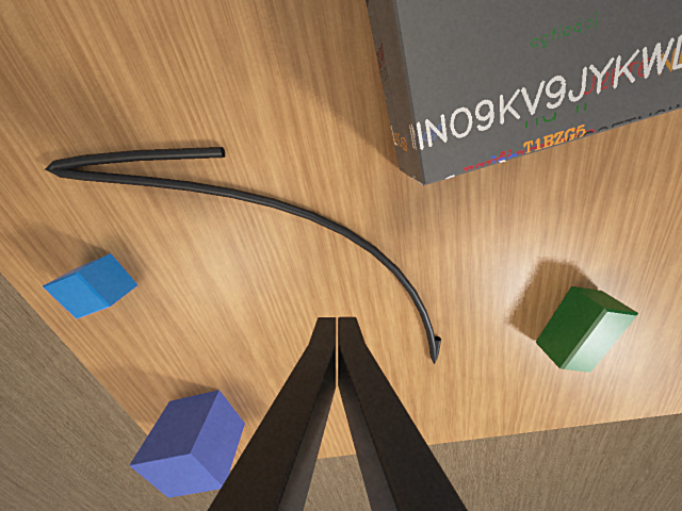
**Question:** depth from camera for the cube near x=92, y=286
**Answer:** Approx. 14 cm.

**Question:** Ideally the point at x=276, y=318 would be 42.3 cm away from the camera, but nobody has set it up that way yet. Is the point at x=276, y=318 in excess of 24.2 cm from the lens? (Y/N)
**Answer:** N.

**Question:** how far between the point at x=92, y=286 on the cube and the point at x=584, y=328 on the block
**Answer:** Approx. 28.1 cm.

